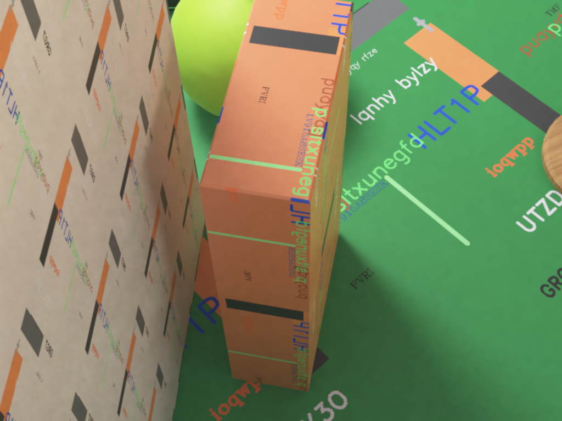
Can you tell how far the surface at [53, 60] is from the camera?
Approximately 21.8 cm
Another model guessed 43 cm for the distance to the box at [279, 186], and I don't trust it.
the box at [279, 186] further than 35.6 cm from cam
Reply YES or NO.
NO
